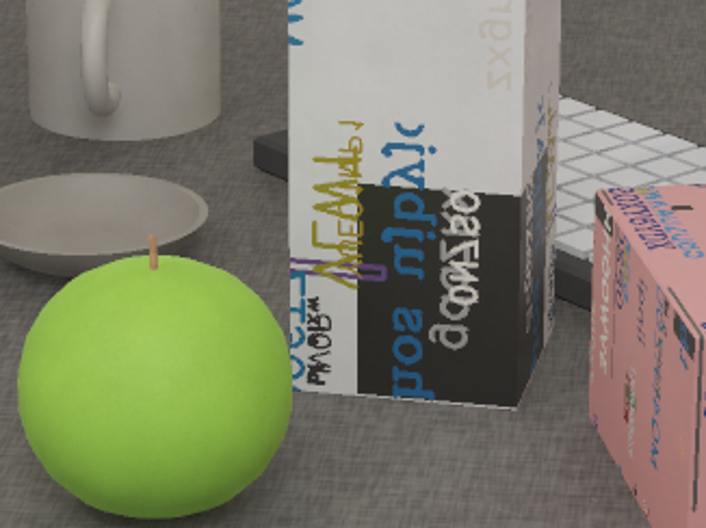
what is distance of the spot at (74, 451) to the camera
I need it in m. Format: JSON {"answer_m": 0.965}
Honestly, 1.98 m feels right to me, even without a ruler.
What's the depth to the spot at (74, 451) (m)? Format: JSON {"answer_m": 0.965}
